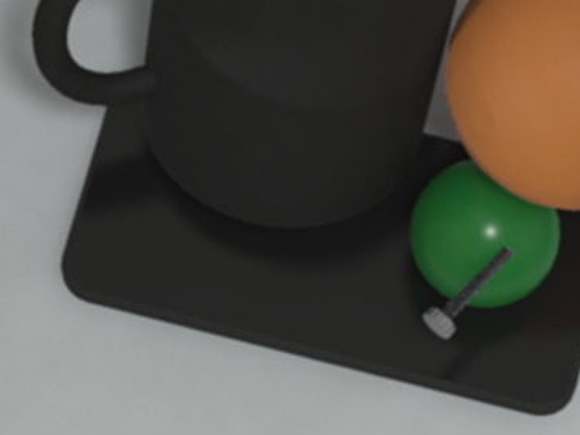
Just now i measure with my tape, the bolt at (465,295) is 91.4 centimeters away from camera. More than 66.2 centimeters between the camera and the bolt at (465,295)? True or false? true
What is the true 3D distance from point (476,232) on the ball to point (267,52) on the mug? 8.8 centimeters
